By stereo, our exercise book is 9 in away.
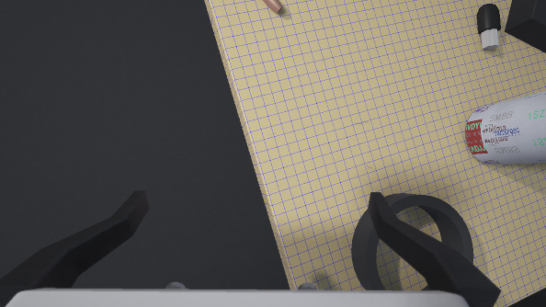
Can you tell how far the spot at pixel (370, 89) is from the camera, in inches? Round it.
About 10 in.
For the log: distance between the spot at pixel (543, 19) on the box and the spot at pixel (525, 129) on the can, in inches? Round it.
About 5 in.
